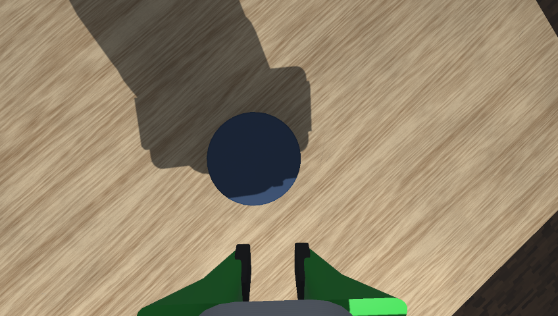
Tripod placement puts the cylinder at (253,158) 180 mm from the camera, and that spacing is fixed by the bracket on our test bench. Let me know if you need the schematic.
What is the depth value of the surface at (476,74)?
The depth is 222 mm.
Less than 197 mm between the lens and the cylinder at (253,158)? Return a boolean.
true
